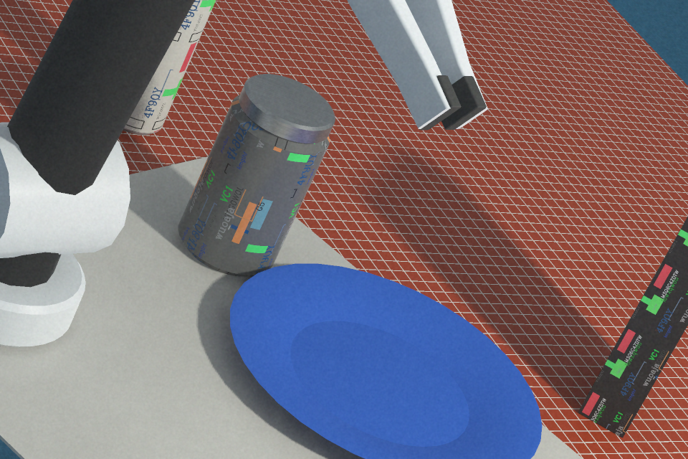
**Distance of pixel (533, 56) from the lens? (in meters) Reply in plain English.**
Pixel (533, 56) has a depth from the camera of 2.33 metres.

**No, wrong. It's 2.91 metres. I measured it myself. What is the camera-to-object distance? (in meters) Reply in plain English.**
Relative to the camera, pixel (533, 56) sits at a depth of 2.91 metres.

